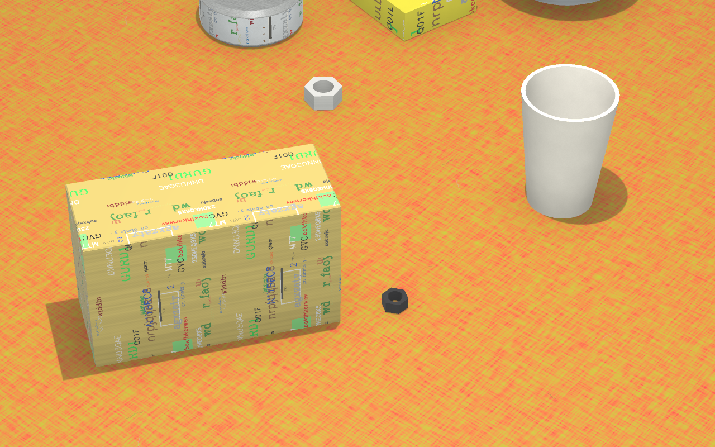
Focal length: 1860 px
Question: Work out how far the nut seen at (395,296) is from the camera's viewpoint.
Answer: 126.8 centimetres

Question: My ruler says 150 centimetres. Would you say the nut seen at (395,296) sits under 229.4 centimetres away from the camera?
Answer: yes

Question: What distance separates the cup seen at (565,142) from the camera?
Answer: 152.1 centimetres

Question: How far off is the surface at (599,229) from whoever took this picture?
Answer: 157.3 centimetres

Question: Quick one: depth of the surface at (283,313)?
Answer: 145.9 centimetres

